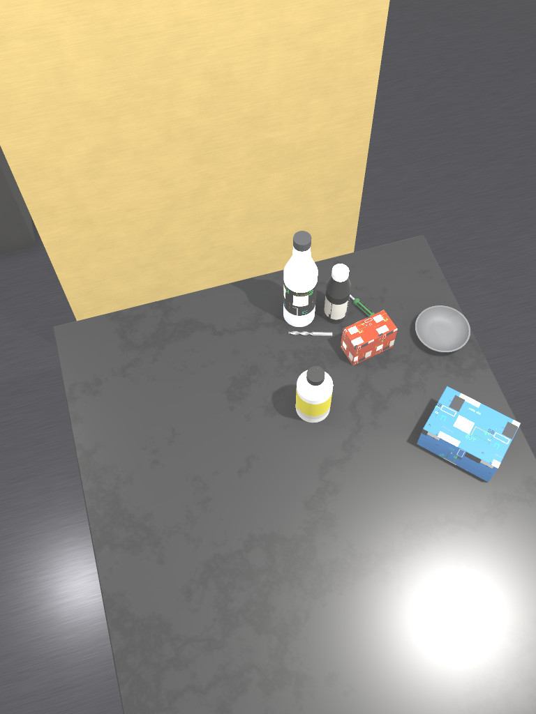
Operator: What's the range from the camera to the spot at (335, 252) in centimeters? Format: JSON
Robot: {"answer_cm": 207.6}
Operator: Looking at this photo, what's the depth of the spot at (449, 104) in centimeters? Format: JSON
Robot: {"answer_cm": 276.1}
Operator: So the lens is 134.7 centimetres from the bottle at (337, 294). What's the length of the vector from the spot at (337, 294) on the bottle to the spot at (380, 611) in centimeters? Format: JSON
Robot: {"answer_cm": 53.8}
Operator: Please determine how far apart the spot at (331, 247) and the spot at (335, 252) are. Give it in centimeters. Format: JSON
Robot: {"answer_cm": 2.7}
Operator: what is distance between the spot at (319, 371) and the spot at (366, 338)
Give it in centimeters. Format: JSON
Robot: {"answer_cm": 14.5}
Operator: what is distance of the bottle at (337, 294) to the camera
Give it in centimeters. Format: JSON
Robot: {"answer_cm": 134.7}
